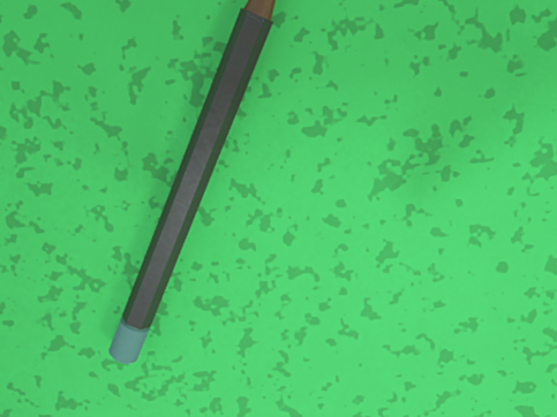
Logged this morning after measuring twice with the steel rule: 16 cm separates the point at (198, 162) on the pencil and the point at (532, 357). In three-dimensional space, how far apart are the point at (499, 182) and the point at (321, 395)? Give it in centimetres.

11.6

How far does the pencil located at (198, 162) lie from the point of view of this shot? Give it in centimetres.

24.7

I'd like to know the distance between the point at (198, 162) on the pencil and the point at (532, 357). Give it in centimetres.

16

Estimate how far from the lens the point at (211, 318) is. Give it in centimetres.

27.6

